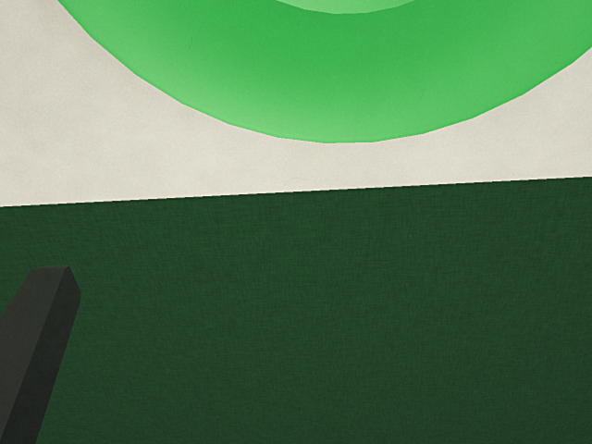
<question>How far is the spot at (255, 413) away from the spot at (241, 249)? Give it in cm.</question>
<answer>87 cm.</answer>
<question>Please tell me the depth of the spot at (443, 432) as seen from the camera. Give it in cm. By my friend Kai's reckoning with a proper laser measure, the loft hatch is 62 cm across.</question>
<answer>227 cm.</answer>
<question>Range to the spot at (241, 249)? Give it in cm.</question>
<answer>159 cm.</answer>
